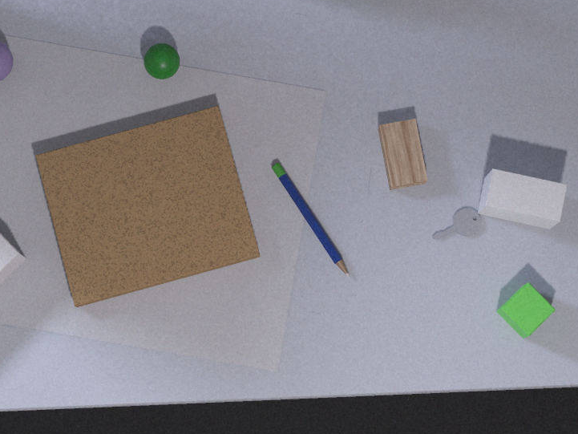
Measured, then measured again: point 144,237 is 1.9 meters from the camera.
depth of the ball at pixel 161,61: 1.91 meters
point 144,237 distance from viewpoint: 1.9 meters
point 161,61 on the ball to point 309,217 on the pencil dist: 0.26 meters
